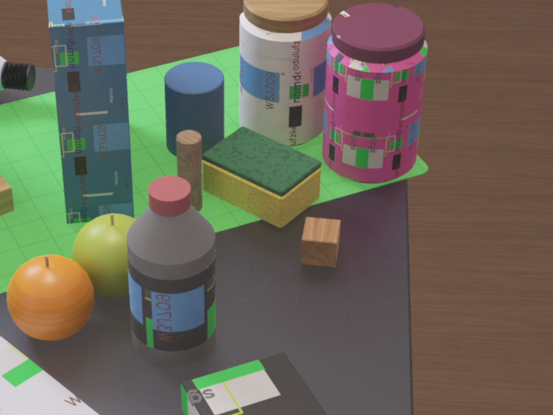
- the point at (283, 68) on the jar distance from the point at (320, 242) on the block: 17 centimetres
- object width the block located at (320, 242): 3 centimetres
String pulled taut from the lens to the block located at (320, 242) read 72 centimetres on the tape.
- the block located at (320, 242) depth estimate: 72 centimetres
